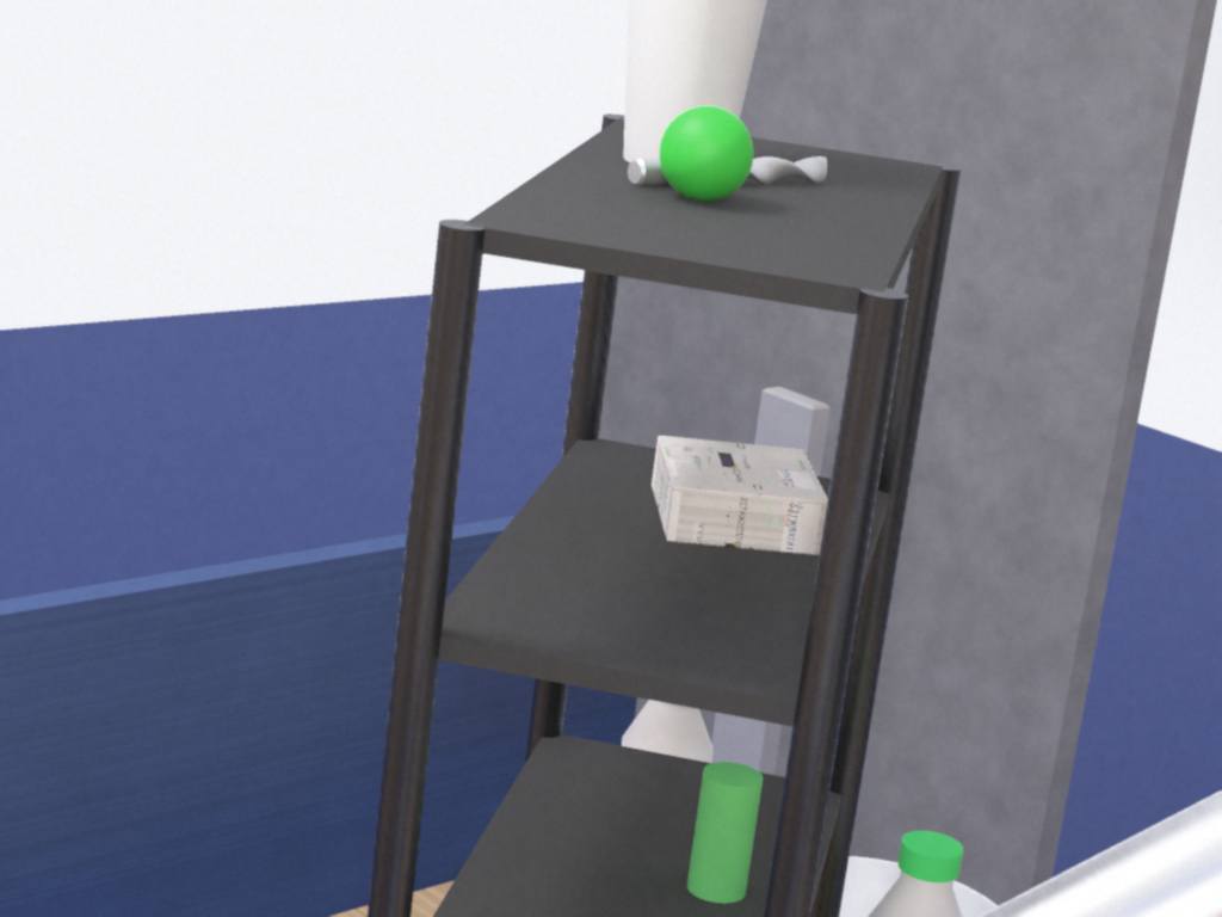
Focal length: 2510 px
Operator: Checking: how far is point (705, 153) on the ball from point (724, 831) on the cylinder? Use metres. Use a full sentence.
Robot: Taking depth into account, point (705, 153) on the ball and point (724, 831) on the cylinder are 0.326 meters apart.
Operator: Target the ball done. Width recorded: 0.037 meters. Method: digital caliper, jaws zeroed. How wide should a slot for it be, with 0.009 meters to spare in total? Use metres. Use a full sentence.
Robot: That would be 0.046 meters.
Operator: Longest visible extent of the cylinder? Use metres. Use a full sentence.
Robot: The span of the cylinder along its longest direction is 0.062 meters.
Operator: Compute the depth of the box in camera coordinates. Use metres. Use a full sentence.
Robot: The box is at a depth of 1.085 meters.
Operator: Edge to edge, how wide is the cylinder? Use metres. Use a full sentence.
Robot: In reality, the cylinder is 0.025 meters wide.
